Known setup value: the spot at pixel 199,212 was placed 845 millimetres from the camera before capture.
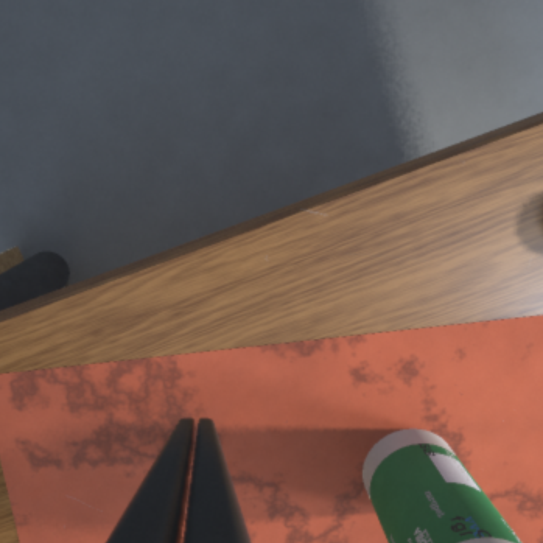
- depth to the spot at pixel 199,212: 845 millimetres
